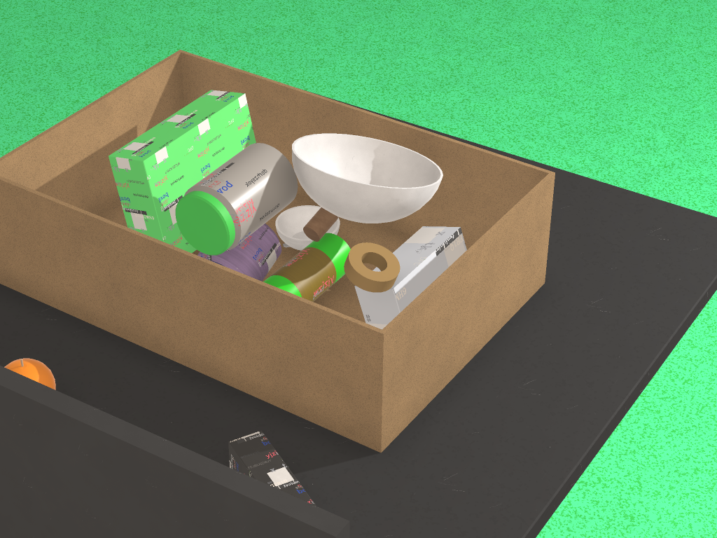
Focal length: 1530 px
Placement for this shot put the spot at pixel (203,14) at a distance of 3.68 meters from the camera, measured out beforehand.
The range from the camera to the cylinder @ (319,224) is 1.72 meters.
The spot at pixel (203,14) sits 3.68 meters from the camera.
